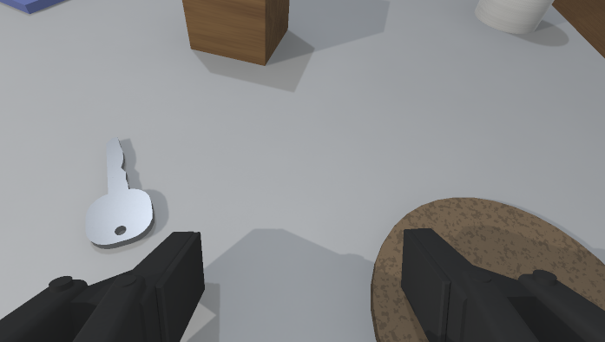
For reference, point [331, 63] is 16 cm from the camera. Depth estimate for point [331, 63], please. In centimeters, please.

16 cm

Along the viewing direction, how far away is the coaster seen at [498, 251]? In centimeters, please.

10 cm

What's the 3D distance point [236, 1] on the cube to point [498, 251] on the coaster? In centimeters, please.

13.1 cm

